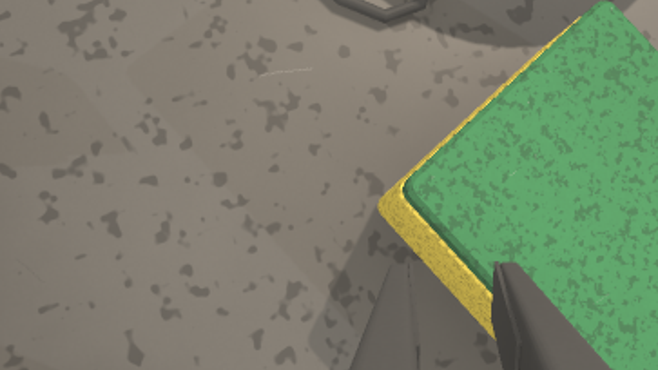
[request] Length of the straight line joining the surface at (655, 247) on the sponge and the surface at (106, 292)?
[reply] Around 11.2 cm
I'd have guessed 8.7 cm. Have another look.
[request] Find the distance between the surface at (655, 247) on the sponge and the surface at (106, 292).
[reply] Around 11.2 cm
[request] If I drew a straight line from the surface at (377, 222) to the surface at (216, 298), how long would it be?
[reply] Around 3.9 cm
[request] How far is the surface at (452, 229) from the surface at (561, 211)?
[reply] Around 2.2 cm
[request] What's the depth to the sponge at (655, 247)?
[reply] Around 13.7 cm
